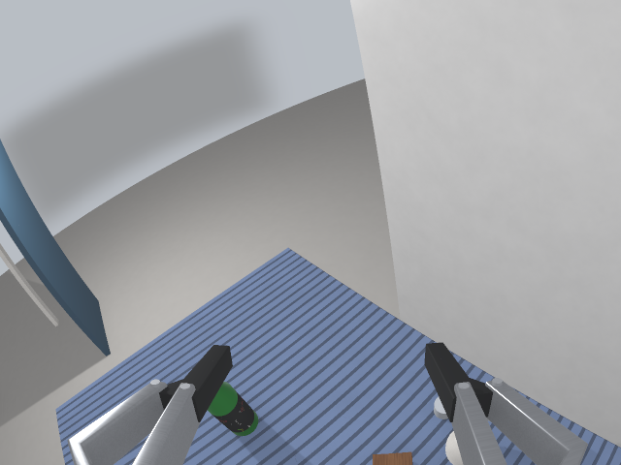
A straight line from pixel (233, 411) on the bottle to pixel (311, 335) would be 19.5 cm long.
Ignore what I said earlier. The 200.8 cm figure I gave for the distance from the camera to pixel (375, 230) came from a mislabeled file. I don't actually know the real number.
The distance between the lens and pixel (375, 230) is 207.9 cm.
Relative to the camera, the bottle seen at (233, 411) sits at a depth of 38.7 cm.
